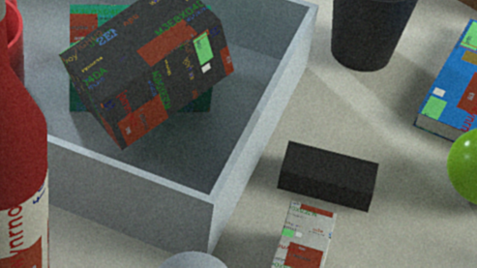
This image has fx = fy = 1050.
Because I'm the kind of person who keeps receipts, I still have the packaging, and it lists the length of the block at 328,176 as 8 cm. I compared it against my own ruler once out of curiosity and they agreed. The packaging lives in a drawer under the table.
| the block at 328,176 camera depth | 92 cm. |
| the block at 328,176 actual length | 8 cm. |
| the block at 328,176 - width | 4 cm. |
